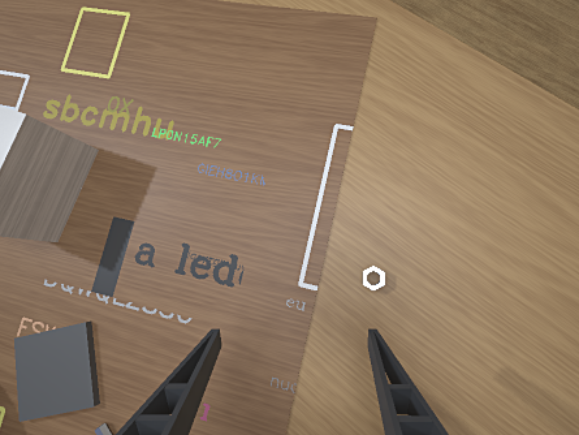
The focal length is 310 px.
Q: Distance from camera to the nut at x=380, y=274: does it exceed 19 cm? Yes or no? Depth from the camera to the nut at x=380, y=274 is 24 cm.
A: Yes.
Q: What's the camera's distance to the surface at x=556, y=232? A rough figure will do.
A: Approximately 23 cm.
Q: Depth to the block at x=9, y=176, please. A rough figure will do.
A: Approximately 26 cm.
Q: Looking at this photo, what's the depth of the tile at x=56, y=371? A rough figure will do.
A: Approximately 28 cm.
